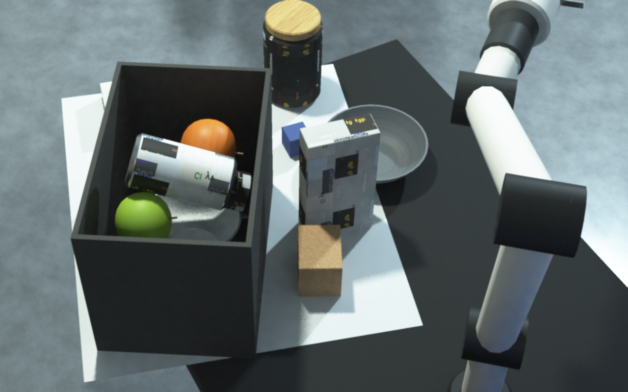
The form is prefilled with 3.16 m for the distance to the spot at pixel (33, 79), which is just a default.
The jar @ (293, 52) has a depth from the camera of 1.55 m.
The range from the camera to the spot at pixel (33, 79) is 2.71 m.
